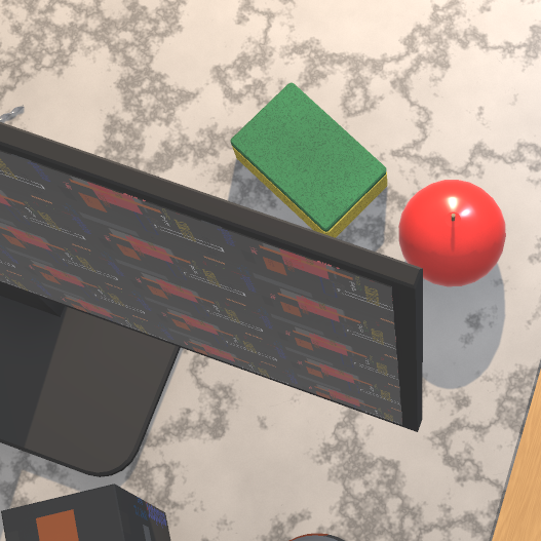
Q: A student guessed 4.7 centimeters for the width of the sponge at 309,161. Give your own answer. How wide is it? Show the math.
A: Depth ≈ 103.3 cm
Endpoints: (277, 196), (341, 127)
Apparent size = √((341 − 277)² + (196 − 127)²) = 94 px
Focal length ≈ 1530 px
True size = depth × apparent size / focal length = 103.3 × 94 / 1530 = 6.3 cm
